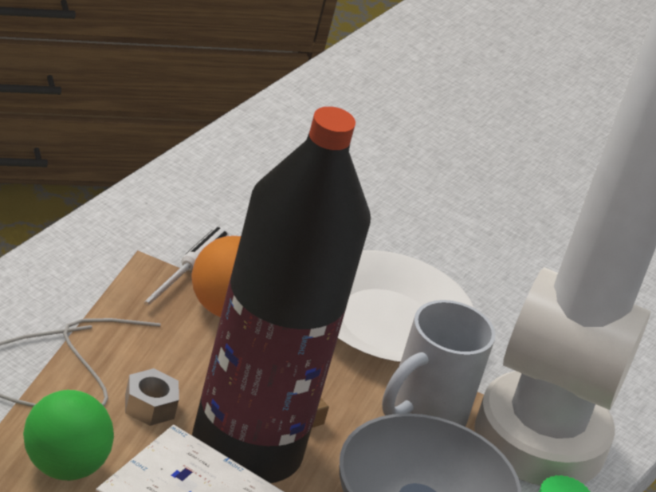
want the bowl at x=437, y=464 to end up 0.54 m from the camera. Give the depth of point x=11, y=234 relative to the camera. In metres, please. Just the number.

3.44

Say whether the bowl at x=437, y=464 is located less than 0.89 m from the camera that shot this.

No.

